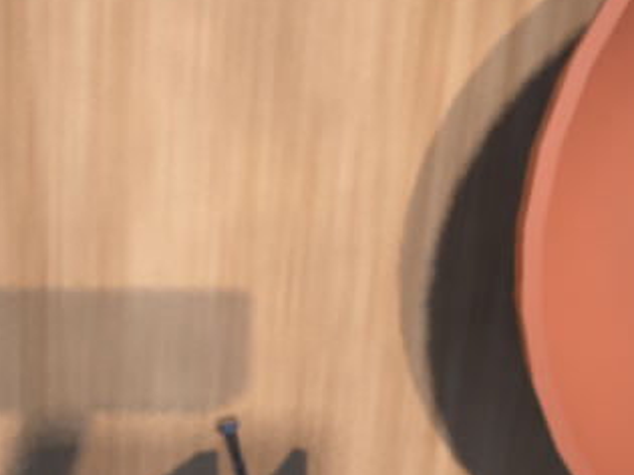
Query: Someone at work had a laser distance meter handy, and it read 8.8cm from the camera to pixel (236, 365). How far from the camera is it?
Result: The stated value is 8.8cm.
